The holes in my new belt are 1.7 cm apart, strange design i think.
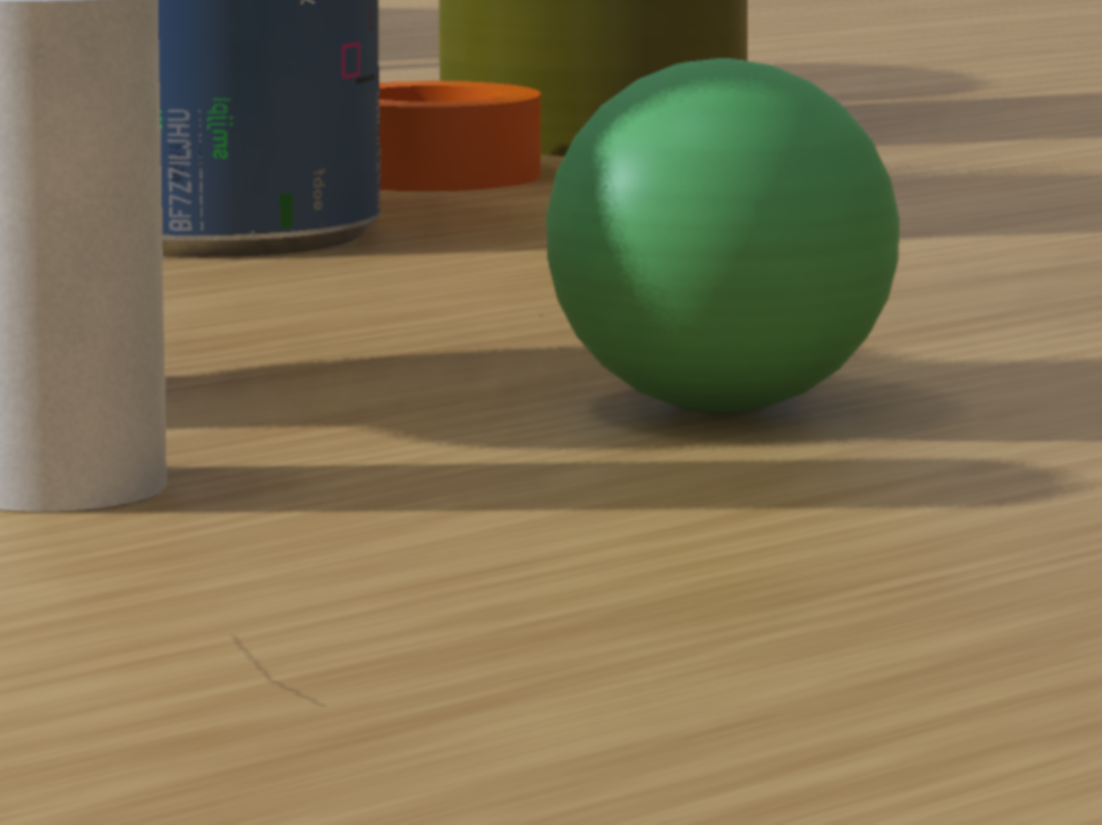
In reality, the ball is 5.5 cm wide.
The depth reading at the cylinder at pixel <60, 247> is 54.2 cm.
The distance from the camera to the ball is 59.5 cm.
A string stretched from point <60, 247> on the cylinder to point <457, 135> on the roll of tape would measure 32.3 cm.
